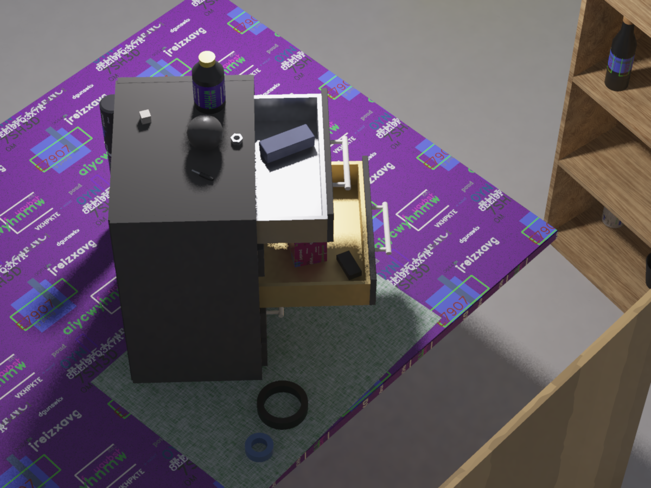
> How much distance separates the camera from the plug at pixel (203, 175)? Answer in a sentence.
That's 307 cm.
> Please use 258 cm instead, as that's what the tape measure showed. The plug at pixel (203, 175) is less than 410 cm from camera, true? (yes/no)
yes
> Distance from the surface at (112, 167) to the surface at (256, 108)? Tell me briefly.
Straight line: 28 cm.
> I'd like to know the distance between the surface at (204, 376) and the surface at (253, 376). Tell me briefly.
8 cm
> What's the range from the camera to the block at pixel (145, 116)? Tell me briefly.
264 cm.
